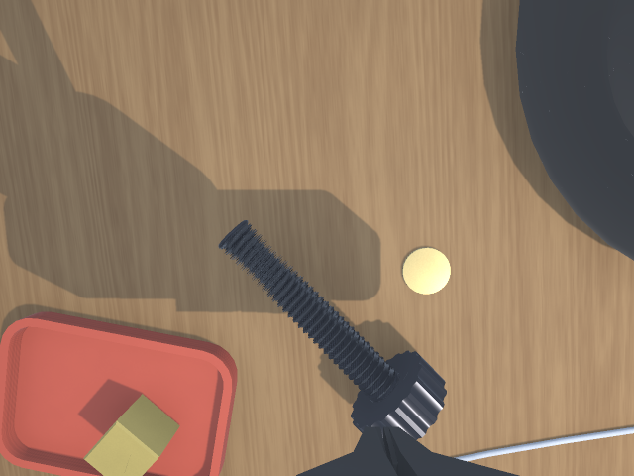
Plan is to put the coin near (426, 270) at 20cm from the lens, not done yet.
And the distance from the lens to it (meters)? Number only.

0.212

